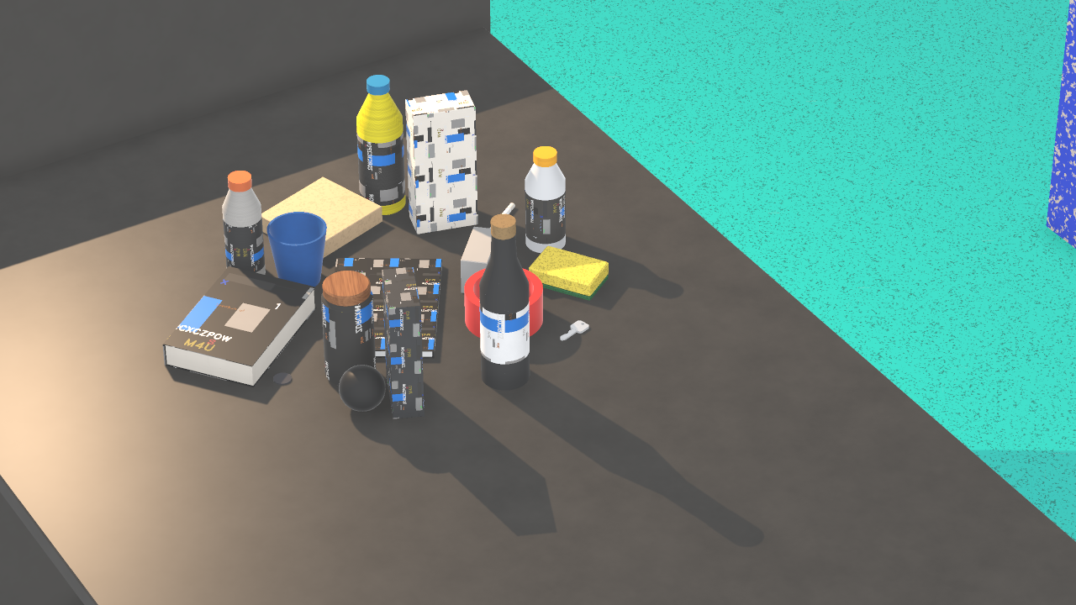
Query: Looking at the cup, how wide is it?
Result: 0.07 metres
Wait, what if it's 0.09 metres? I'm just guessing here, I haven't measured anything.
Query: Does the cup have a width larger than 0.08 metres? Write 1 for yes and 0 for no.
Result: 0
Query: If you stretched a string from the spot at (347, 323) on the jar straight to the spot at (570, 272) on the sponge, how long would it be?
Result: 0.35 metres
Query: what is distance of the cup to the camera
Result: 4.1 metres
